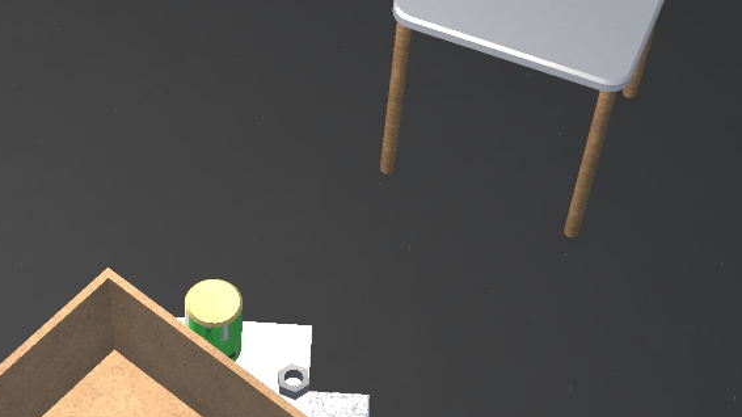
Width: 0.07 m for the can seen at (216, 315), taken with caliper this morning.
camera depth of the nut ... 2.42 m.
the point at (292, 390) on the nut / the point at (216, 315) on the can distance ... 0.14 m.
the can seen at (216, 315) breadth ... 0.07 m.
